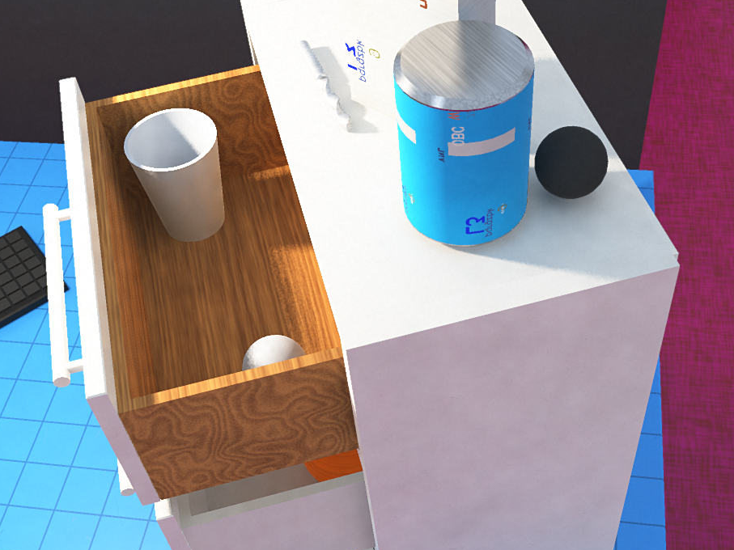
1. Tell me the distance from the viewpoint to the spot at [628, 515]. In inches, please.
38.4
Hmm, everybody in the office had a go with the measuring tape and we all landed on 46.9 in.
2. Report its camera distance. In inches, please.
46.9
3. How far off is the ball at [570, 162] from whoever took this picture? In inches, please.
27.8
